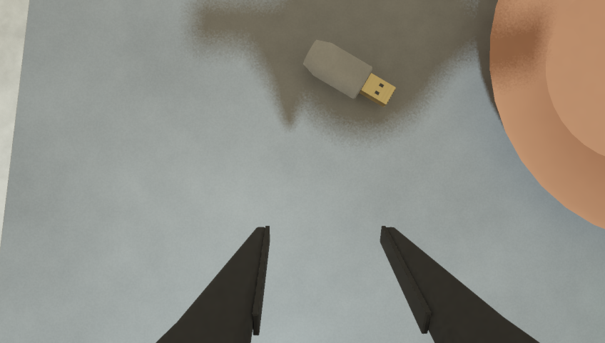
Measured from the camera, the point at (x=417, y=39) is 14 cm away.
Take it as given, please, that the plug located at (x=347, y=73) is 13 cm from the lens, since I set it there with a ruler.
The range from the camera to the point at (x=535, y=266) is 14 cm.
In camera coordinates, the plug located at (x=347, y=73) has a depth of 13 cm.
